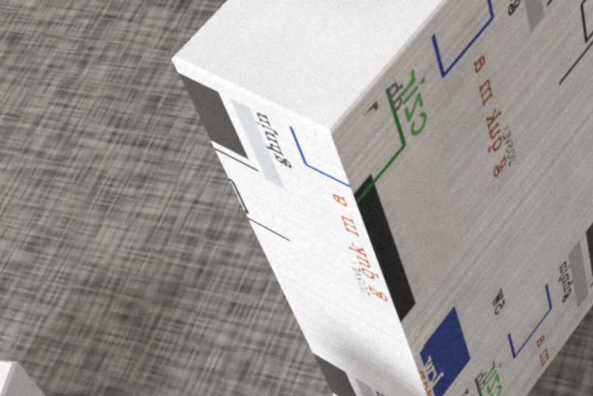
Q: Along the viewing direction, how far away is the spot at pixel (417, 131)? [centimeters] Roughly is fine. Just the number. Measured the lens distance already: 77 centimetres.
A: 77
